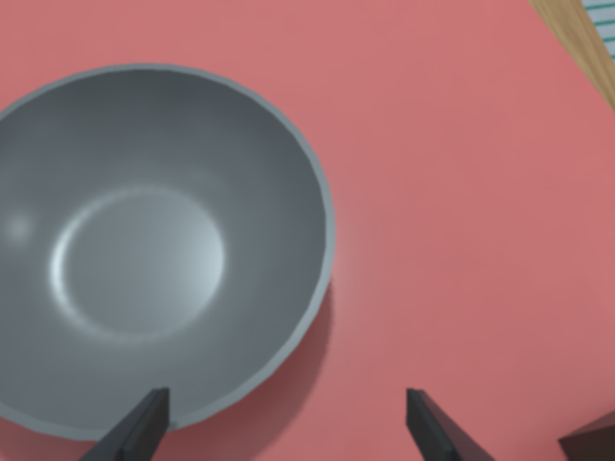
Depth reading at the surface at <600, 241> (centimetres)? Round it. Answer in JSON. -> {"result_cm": 24}
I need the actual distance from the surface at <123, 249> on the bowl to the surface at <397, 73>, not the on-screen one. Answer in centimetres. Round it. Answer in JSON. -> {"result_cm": 14}
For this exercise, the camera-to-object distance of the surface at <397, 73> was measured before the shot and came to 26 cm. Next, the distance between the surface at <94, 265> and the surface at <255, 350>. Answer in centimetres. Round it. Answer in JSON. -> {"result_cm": 7}
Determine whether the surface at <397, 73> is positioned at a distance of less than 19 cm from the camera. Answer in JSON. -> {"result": false}
